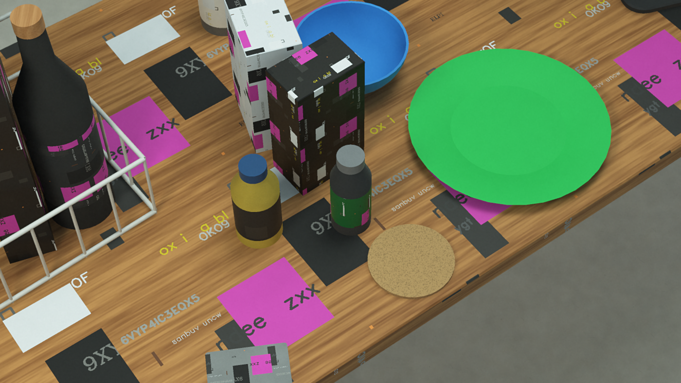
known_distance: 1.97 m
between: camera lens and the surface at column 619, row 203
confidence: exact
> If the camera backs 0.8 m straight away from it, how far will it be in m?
It works out to 2.77 m.
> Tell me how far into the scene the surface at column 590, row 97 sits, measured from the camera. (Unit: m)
The depth is 1.2 m.
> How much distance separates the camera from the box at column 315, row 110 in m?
The depth is 1.06 m.
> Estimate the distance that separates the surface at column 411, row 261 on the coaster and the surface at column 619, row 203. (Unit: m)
I get 0.95 m.
